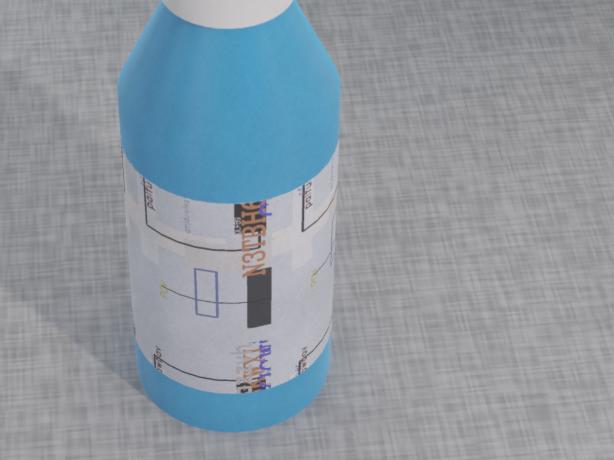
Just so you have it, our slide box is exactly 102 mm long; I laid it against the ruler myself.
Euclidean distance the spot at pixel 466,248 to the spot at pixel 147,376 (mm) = 103
